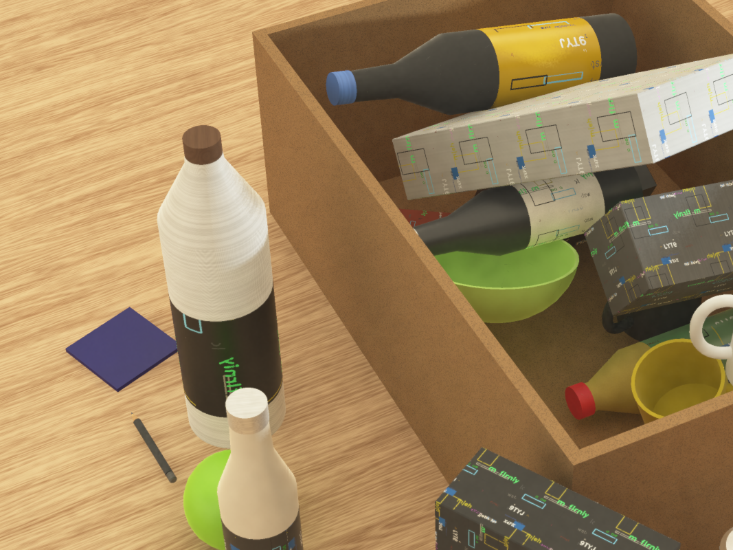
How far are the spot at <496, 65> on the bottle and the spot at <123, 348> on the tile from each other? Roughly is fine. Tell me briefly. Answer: It's about 44 centimeters.
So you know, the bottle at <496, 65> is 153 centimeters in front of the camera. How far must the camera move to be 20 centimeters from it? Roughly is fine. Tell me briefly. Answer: That would be 133 centimeters.
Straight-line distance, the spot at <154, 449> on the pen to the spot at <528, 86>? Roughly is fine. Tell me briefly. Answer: It comes to 48 centimeters.
